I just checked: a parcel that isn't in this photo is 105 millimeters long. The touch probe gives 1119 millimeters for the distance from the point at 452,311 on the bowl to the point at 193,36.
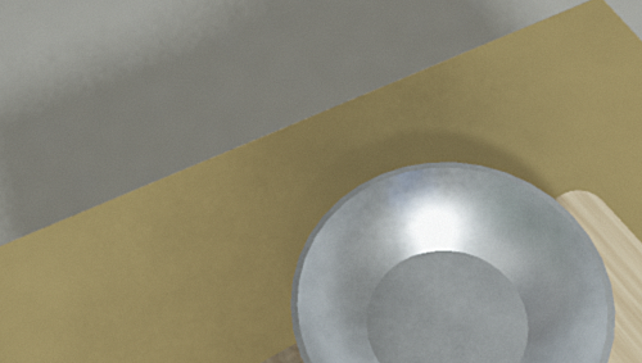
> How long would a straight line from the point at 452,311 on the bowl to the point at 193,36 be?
1119 millimeters.
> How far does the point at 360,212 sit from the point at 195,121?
957 millimeters.
